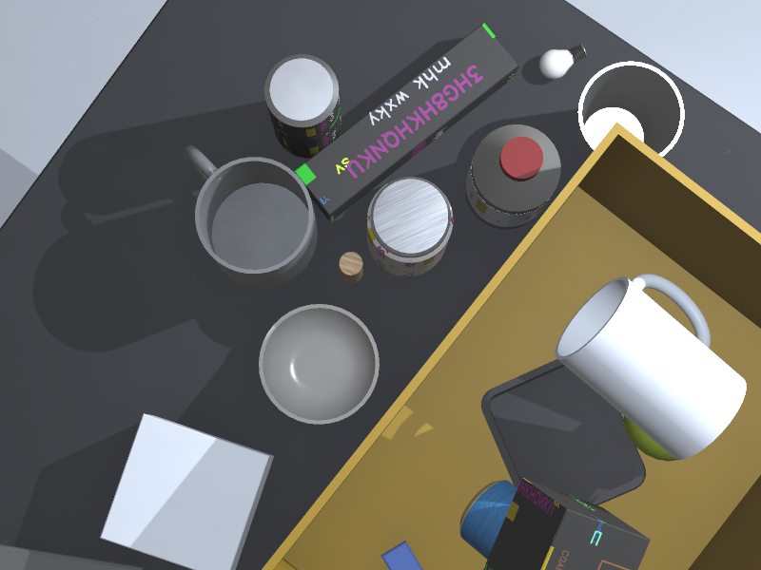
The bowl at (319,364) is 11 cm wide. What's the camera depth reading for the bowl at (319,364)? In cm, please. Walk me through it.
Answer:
True span ≈ 11.0 cm, as given
Opposite edges: (276, 406), (360, 322)
Apparent span = √((360 − 276)² + (406 − 322)²) = 119 px
Focal length ≈ 1700 px
Depth = focal length × true span ÷ apparent span = 1700 × 11.0 ÷ 119 = 157.1 cm
